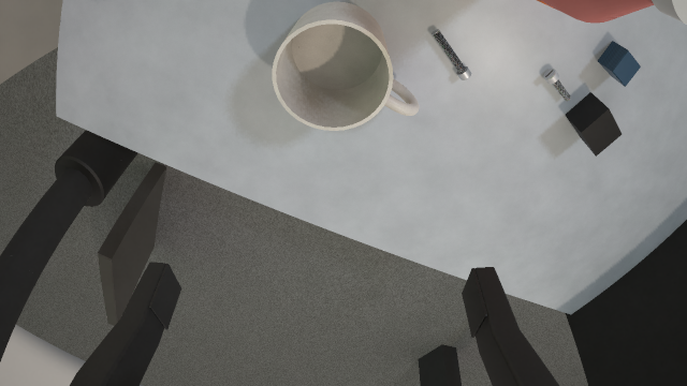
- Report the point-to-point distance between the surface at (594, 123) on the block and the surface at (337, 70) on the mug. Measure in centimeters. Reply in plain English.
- The distance is about 26.4 centimetres.
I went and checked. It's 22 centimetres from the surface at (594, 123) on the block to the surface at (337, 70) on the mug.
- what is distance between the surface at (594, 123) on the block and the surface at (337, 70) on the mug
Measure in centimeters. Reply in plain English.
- It comes to 22 centimetres.
